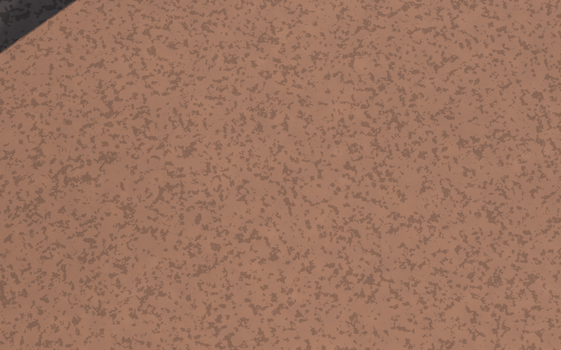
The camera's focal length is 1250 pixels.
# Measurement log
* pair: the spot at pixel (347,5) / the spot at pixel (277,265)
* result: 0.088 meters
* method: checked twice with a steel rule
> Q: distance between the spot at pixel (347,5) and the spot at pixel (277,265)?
0.088 meters
